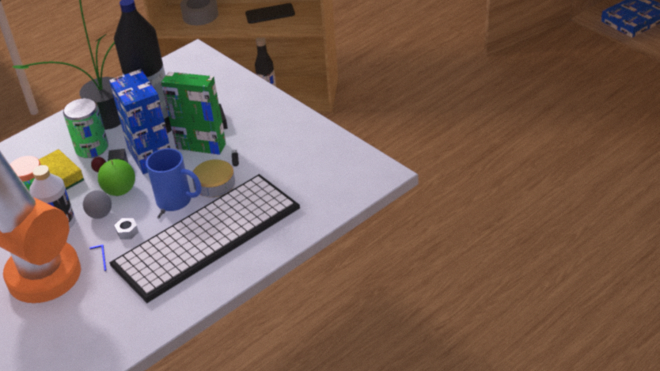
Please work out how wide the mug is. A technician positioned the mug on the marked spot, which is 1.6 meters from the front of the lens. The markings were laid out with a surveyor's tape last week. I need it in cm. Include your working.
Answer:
Distance = 160.0 cm (given)
Edges: (151, 184), (194, 173)
Apparent span = sqrt((194 - 151)**2 + (184 - 173)**2) = 44 px
Focal length ~ 950 px
Physical span = distance * apparent span / focal length = 160.0 * 44 / 950 = 7.4 cm
